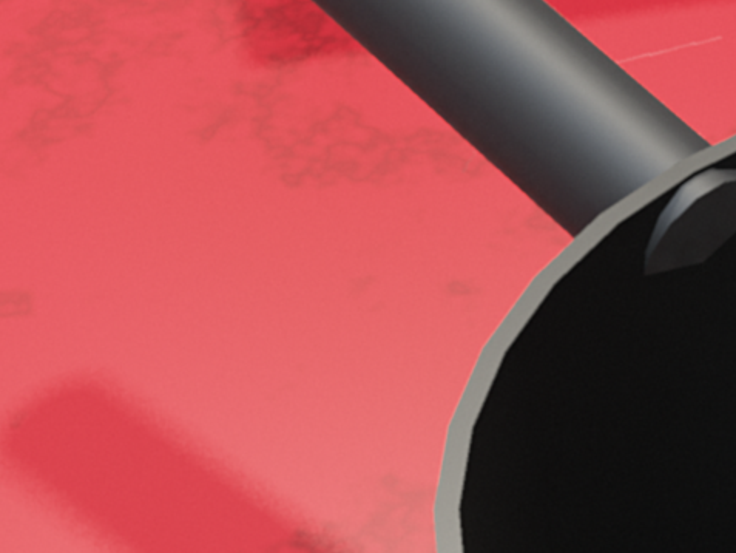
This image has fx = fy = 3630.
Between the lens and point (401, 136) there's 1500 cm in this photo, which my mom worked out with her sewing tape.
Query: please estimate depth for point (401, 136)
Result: It looks closer to 64.4 cm, so I'd double-check that 1500 cm.
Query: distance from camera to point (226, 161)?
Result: about 64.3 cm
